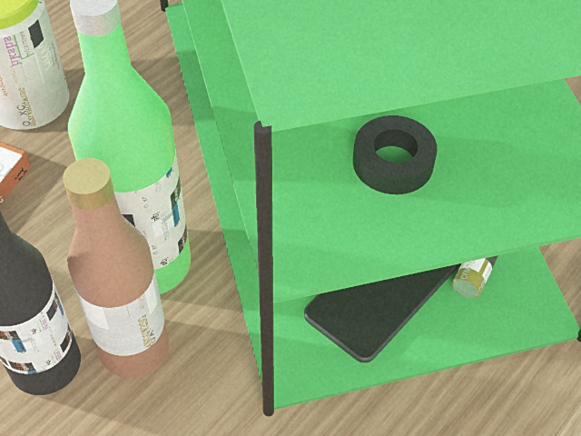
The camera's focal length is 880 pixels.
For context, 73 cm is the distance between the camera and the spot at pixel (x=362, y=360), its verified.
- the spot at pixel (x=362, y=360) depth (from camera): 73 cm
